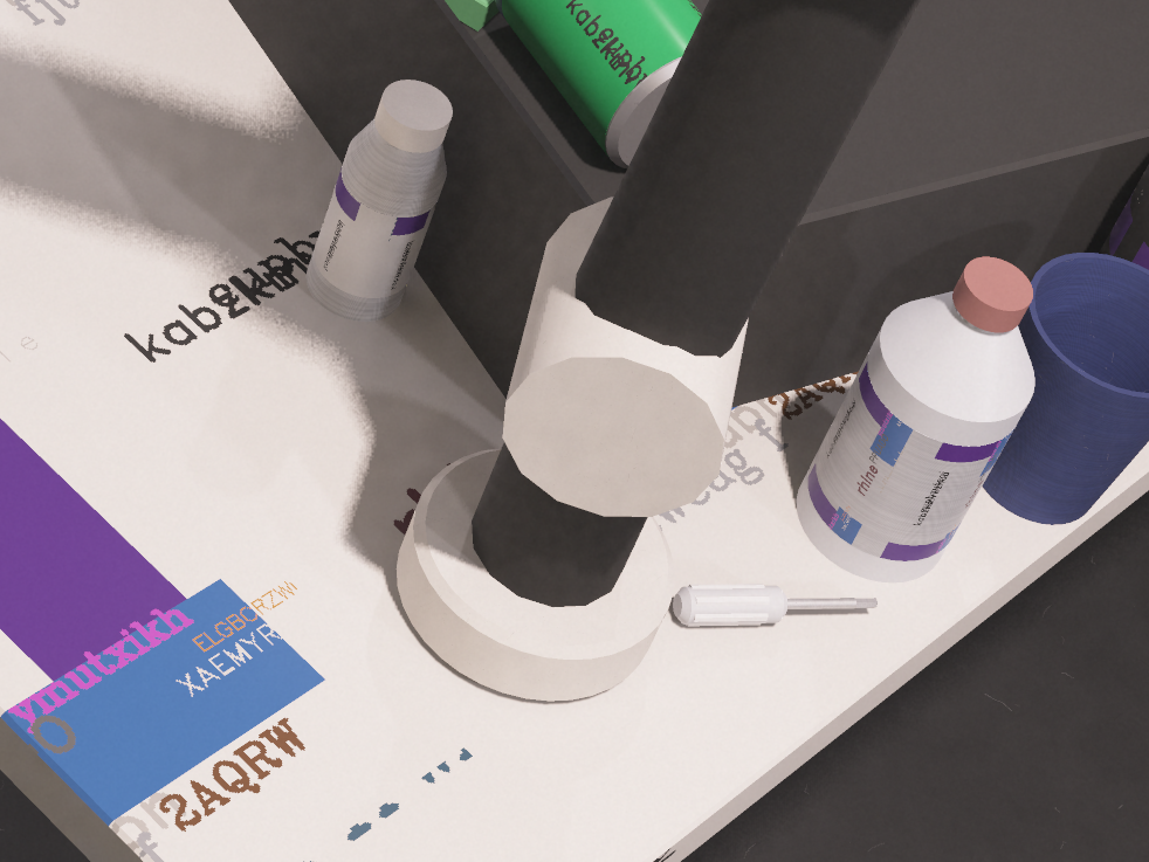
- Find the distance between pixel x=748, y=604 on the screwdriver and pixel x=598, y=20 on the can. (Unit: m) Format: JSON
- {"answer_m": 0.3}
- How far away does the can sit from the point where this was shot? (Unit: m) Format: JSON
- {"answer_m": 1.56}
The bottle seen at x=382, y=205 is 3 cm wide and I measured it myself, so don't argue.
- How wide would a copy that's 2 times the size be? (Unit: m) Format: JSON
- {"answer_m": 0.06}
